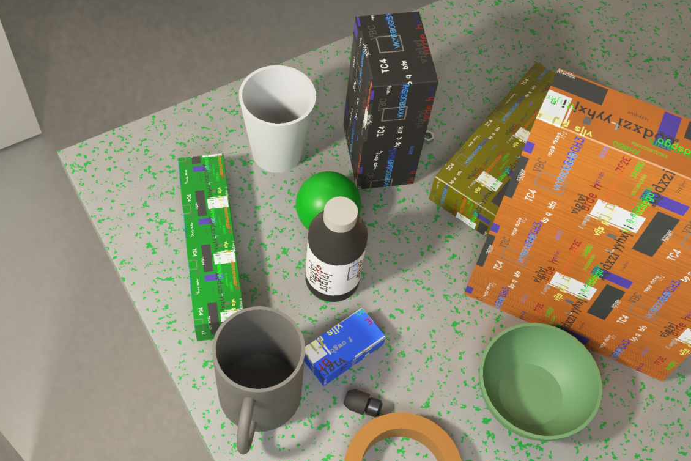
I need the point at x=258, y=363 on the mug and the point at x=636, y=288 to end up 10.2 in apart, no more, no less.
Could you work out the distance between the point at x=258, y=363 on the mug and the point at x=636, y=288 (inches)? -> 13.8
